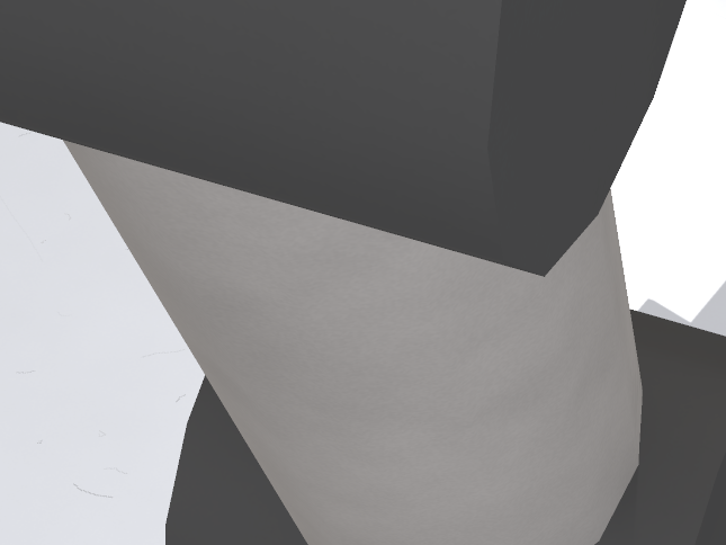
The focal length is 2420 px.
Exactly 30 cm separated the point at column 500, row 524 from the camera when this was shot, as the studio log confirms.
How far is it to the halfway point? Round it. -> 15 cm
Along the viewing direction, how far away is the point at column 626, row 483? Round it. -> 33 cm
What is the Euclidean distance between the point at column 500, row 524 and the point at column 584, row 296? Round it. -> 4 cm
